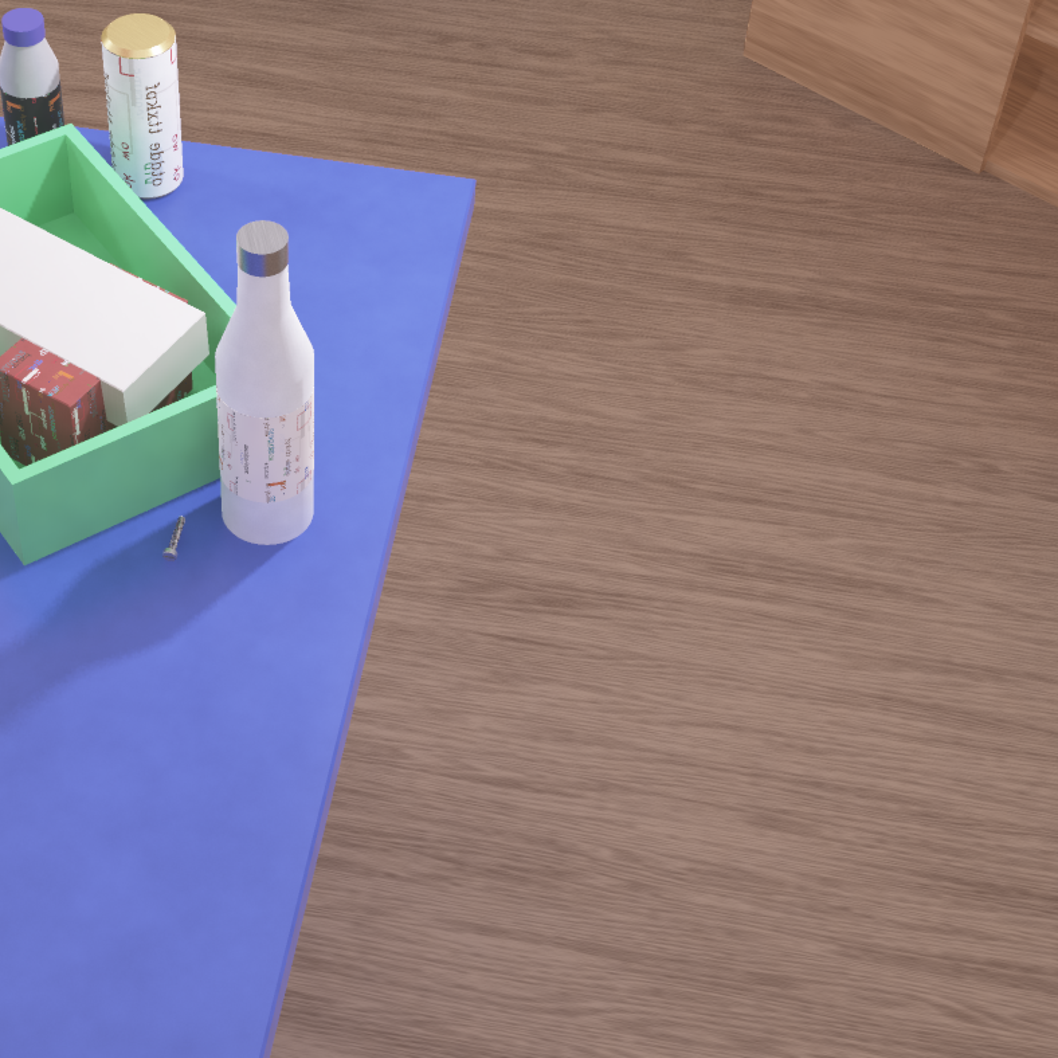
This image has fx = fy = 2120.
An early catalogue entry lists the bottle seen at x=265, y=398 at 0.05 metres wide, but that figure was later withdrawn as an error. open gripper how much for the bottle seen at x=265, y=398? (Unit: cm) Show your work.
Distance ~ 127.6 cm
Opposite edges: (216, 382), (313, 382)
Size in pixels = 313 - 216 = 97 px
Physical size = distance * size in pixels / focal length = 127.6 * 97 / 2120 = 5.8 cm
